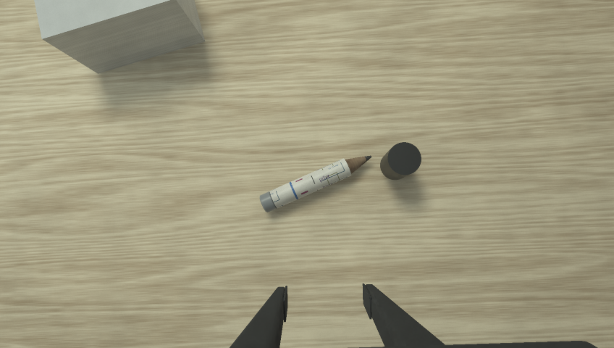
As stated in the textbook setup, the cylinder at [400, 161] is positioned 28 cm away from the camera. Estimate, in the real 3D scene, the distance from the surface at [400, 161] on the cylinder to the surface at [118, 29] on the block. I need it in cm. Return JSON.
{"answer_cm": 25.5}

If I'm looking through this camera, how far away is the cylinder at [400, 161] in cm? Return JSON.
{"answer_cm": 28}

